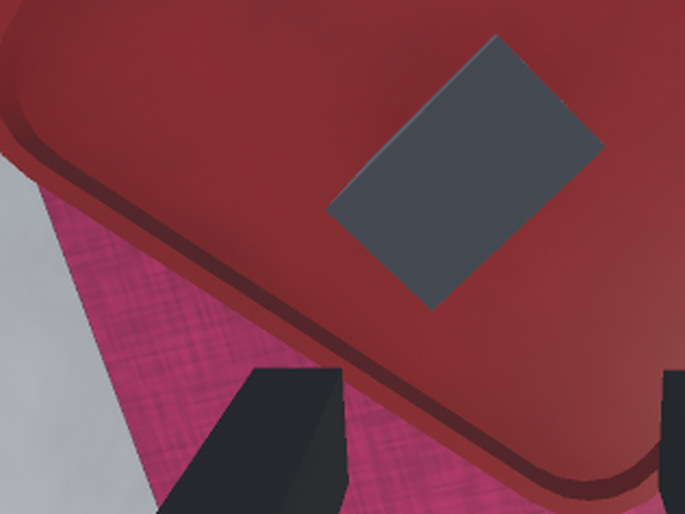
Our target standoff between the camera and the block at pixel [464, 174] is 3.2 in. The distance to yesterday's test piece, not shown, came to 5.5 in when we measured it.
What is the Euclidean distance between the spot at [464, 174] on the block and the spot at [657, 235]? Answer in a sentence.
I get 3.4 in.
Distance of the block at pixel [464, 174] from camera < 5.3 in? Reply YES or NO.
NO
